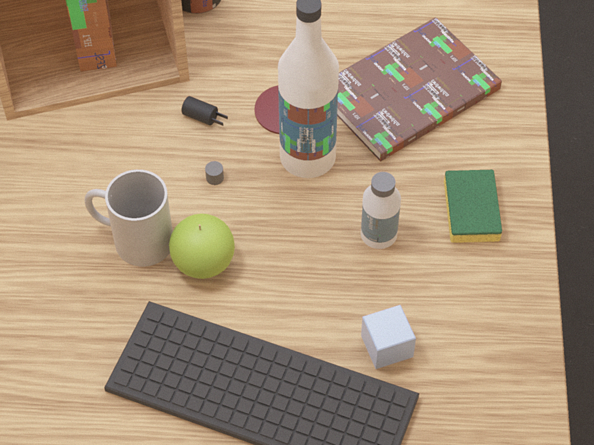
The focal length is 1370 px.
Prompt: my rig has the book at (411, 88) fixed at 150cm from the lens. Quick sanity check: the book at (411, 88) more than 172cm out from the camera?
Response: No.

